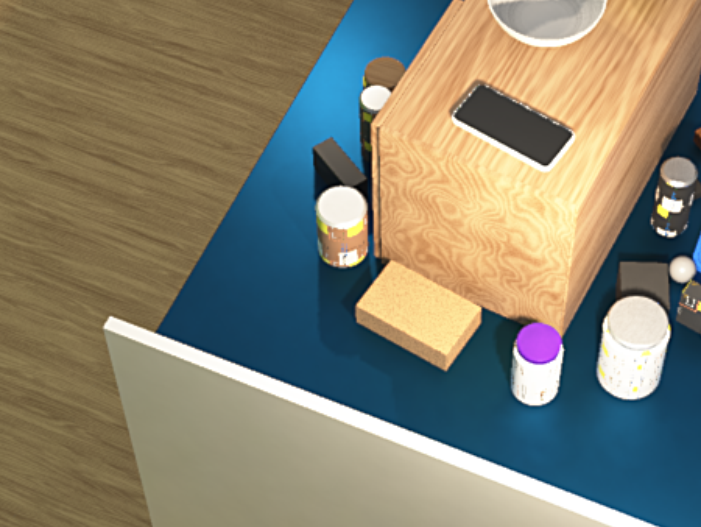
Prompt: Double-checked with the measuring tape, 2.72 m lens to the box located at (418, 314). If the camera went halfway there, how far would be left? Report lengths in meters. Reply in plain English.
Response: That would be 1.36 m.

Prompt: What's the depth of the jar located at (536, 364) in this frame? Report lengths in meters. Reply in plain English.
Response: It's 2.59 m away.

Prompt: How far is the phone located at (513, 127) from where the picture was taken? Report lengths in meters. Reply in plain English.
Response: Depth: 2.54 m.

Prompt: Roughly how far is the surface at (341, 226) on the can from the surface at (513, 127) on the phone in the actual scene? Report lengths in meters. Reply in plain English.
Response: Straight line: 0.33 m.

